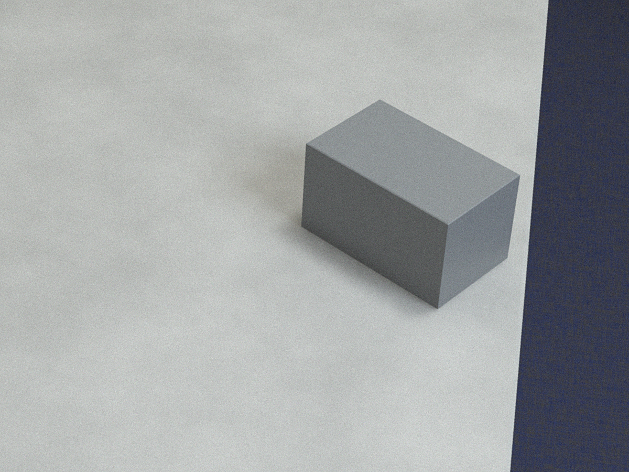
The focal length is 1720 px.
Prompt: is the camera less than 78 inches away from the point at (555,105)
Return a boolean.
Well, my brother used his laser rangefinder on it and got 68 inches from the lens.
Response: true

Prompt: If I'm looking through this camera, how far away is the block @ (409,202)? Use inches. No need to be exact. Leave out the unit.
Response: 22

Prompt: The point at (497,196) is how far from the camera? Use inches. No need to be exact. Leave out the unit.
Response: 23

